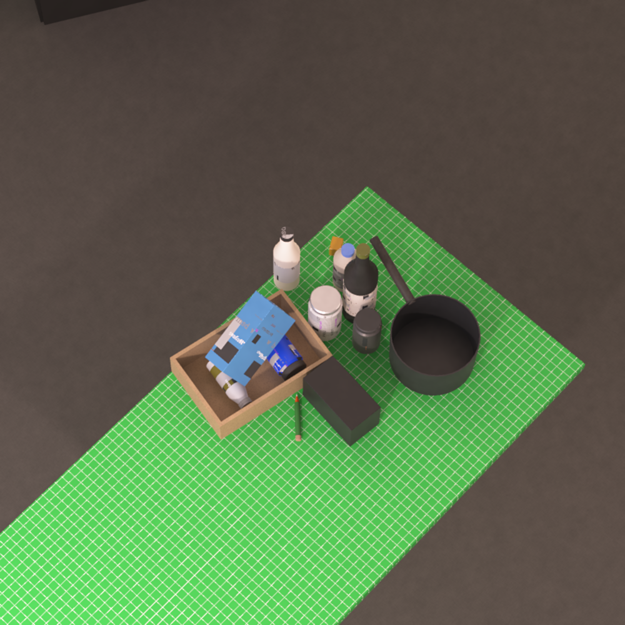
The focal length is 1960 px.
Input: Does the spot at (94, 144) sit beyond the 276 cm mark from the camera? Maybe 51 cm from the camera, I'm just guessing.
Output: Yes.
